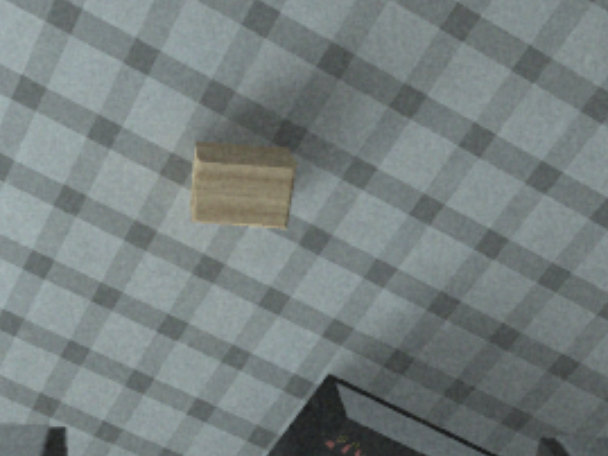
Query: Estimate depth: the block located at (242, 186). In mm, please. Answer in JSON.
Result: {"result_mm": 248}
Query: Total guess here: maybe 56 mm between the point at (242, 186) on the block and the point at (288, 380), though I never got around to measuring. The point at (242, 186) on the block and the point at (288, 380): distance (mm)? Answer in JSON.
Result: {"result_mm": 99}
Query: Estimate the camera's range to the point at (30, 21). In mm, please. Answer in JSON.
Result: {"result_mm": 238}
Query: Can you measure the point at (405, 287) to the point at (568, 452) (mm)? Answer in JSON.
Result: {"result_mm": 187}
